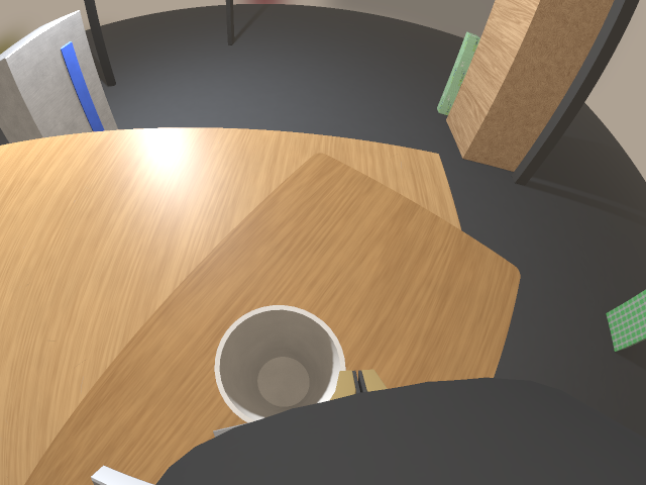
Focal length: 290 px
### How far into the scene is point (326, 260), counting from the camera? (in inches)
Roughly 12.3 in from the viewpoint.

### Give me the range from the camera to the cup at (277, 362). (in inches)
Roughly 9.6 in from the viewpoint.

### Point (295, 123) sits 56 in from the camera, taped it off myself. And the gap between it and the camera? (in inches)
56 in.

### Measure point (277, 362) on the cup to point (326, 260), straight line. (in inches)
Straight line: 4.7 in.

